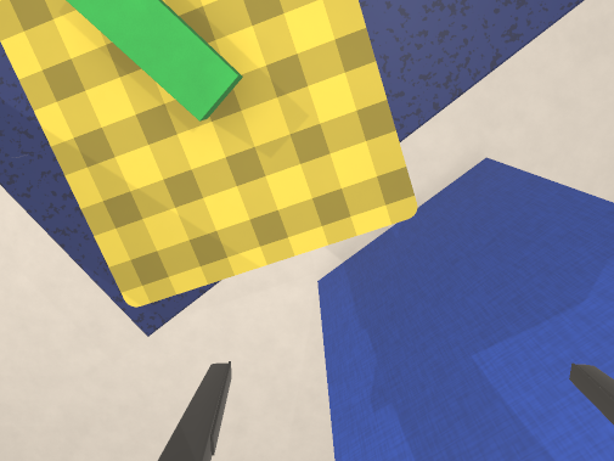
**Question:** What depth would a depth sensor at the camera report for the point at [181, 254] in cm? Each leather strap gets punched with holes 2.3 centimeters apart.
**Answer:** about 42.7 centimetres

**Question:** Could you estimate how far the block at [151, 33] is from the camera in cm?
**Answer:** about 34.3 centimetres

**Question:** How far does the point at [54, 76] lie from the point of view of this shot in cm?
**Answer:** about 38.1 centimetres

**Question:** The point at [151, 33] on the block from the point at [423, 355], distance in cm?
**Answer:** about 57.3 centimetres

